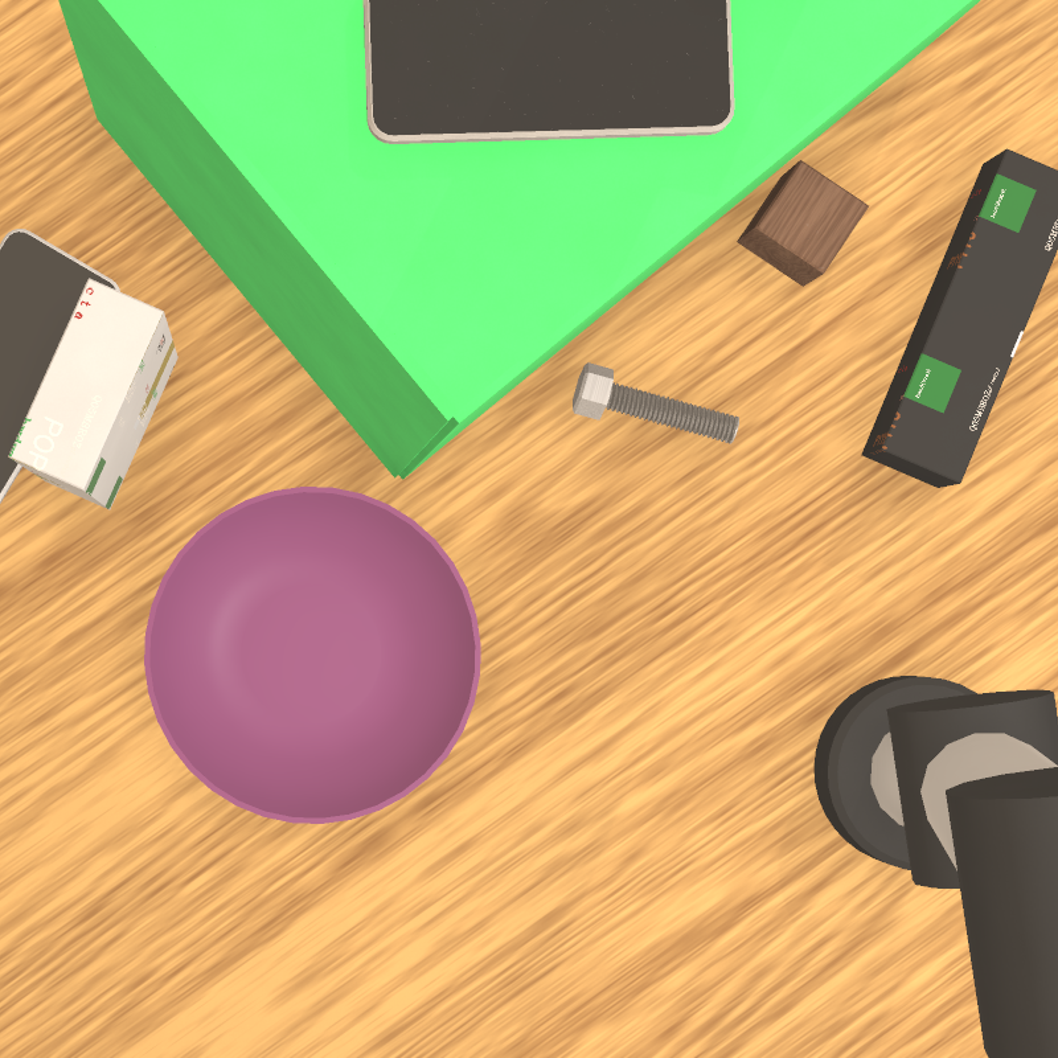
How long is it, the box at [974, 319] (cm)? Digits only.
18
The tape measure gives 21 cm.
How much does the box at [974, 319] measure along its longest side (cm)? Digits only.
21
